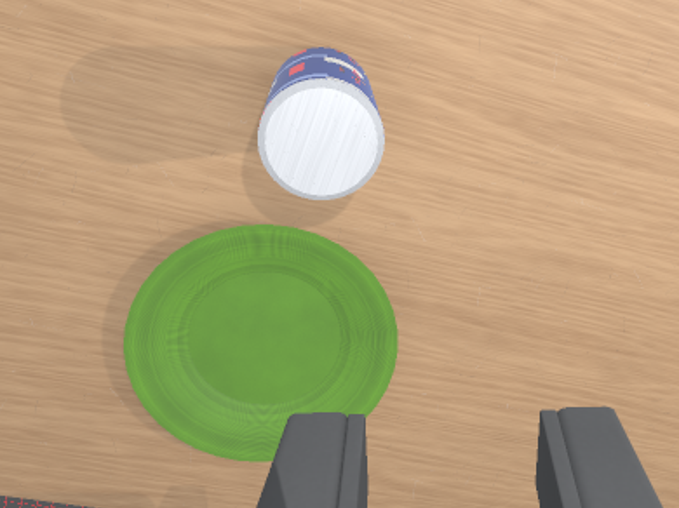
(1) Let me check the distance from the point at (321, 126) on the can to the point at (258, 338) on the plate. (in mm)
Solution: approx 226 millimeters
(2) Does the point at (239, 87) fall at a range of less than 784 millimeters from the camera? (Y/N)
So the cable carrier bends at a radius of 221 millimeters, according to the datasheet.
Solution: Y
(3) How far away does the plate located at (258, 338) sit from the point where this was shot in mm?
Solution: I'd say 578 millimeters.
